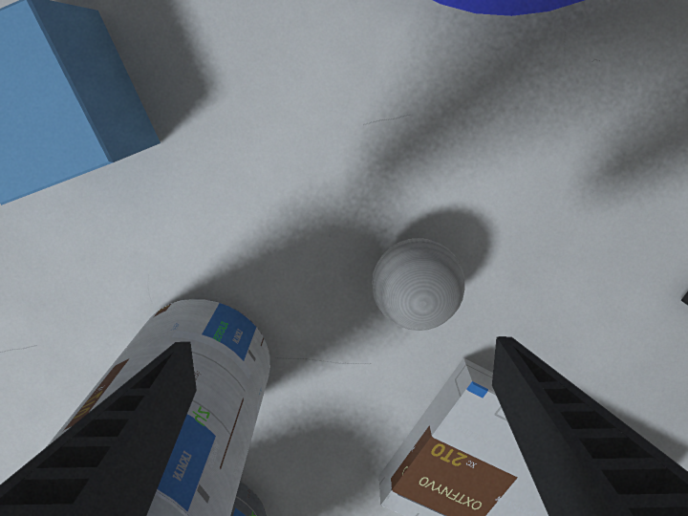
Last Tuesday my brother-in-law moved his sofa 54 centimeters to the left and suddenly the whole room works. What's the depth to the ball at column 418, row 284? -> 20.8 centimeters
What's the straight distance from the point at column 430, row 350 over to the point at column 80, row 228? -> 17.6 centimeters
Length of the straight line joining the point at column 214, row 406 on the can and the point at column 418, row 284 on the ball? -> 8.9 centimeters
